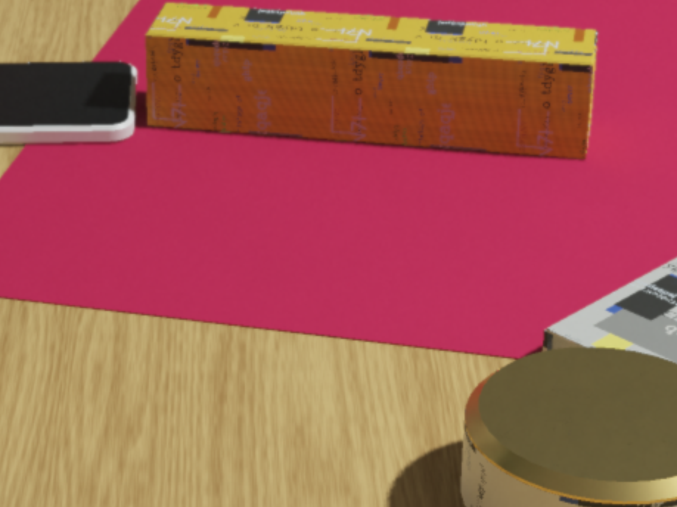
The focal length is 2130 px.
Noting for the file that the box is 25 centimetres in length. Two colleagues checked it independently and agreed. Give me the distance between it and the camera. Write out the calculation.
True size ≈ 25.0 cm, as given
Endpoints: (146, 63), (591, 94)
Apparent size = √((591 - 146)² + (94 - 63)²) = 446 px
Depth = focal length · true size / apparent size = 2130 · 25.0 / 446 = 119.4 cm
